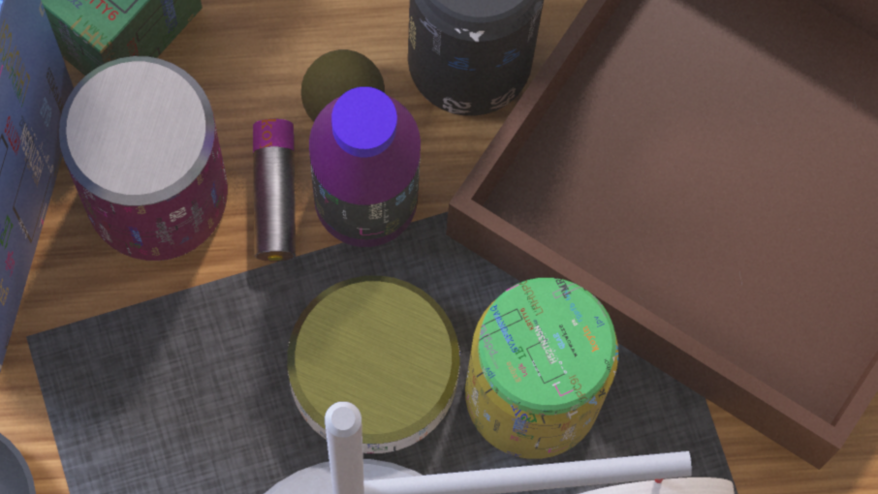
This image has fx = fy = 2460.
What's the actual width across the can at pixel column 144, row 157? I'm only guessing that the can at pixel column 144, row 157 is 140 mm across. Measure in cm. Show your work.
Depth ≈ 115.7 cm
Edges: (73, 182), (217, 135)
Apparent size = sqrt((217 - 73)^2 + (182 - 135)^2) = 151 px
True size = depth * apparent size / focal length = 115.7 * 151 / 2460 = 7.1 cm
